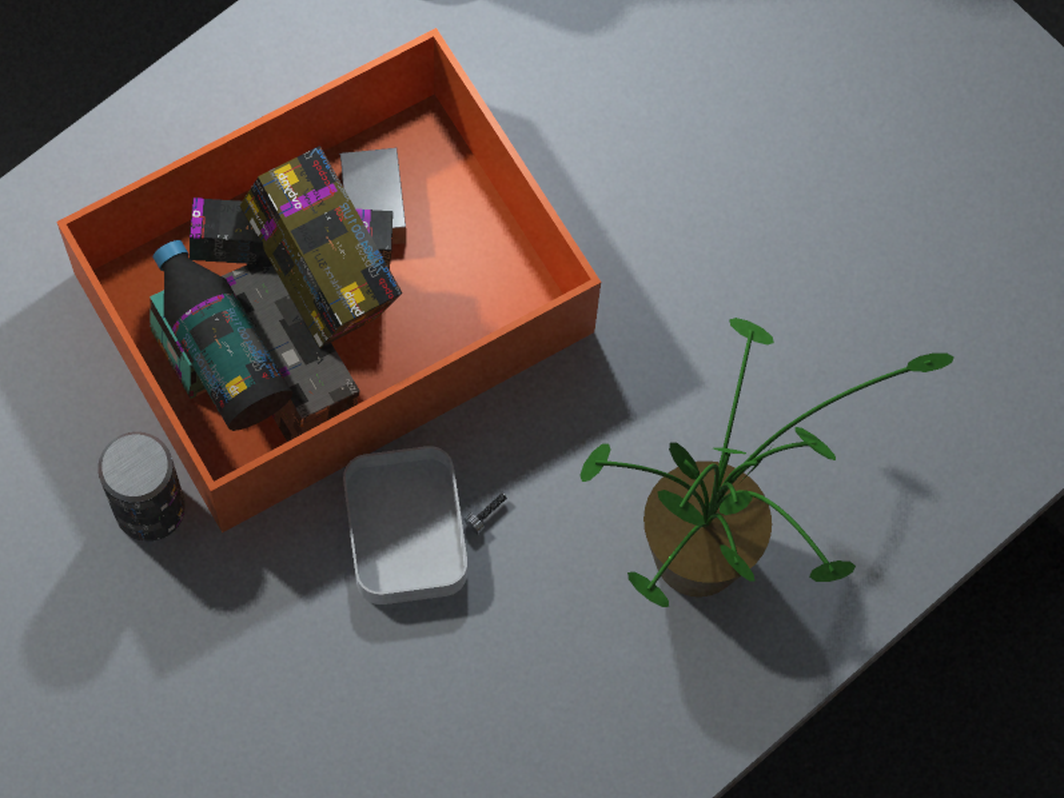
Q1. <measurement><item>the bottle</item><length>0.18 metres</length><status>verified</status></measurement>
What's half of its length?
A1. 0.09 metres.

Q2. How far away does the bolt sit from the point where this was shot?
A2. 2.36 metres.

